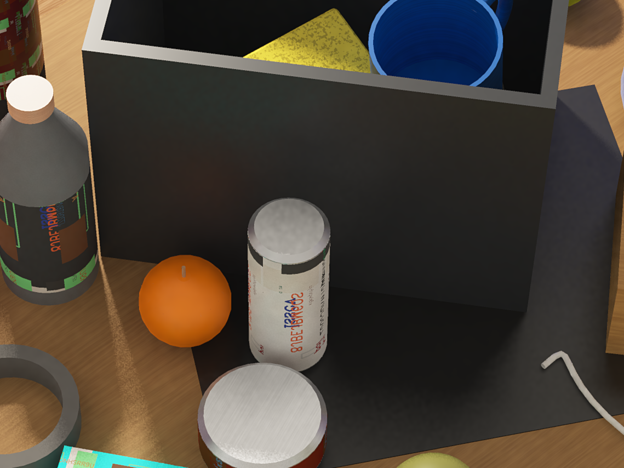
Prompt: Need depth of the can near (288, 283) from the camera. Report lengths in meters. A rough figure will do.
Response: about 1.6 meters

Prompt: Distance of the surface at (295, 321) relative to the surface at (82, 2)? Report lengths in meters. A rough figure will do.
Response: about 0.4 meters

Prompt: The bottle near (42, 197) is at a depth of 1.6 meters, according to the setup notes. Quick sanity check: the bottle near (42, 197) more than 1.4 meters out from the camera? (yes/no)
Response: yes

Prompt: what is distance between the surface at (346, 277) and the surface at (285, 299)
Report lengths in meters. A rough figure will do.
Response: about 0.1 meters

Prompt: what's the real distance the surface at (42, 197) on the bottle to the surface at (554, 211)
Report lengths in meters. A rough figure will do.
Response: about 0.4 meters

